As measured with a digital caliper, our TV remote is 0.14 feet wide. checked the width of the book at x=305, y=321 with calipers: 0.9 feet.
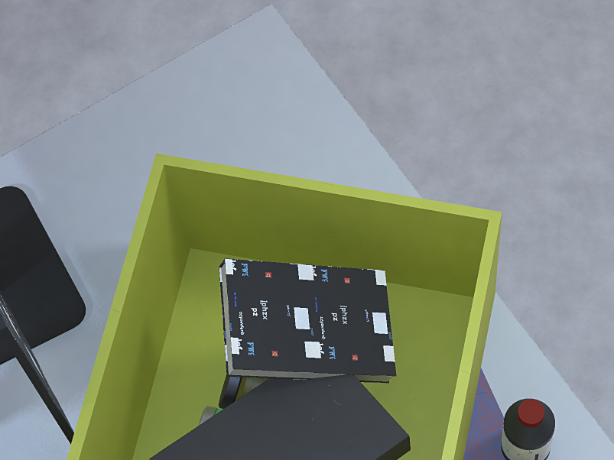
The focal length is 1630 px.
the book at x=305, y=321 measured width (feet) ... 0.9
